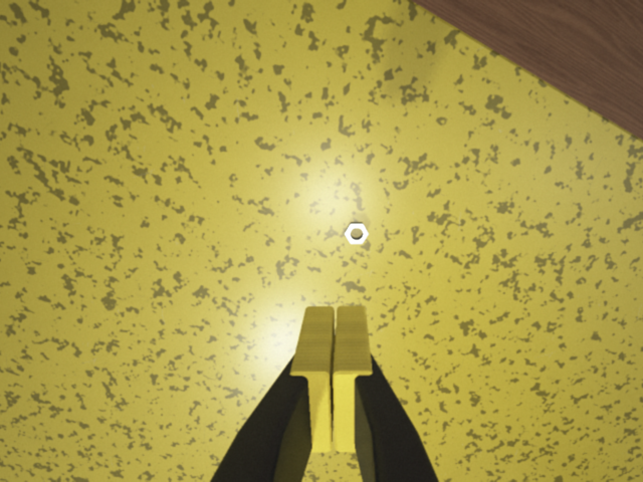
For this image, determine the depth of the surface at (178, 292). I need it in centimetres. ~22.8 cm
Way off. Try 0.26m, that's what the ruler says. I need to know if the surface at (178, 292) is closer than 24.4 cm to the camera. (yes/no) no
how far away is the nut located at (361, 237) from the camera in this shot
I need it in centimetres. ~23 cm
